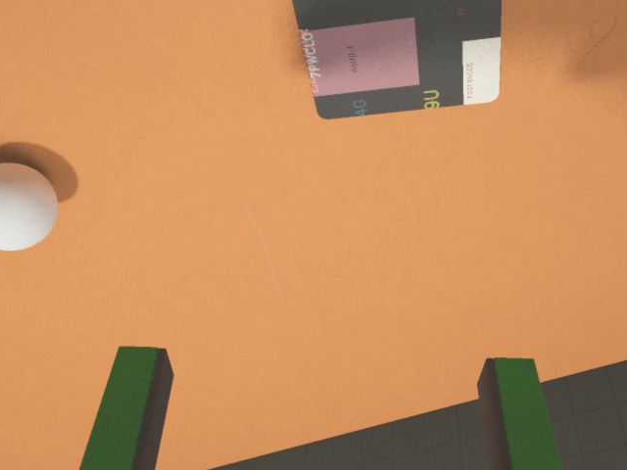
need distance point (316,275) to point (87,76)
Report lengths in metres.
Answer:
roughly 0.114 m
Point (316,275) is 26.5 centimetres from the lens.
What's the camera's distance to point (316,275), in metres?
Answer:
That's given as 0.265 m.
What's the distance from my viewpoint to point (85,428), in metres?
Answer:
The depth is 0.383 m.
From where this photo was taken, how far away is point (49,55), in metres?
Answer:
The camera is 0.194 m from point (49,55).
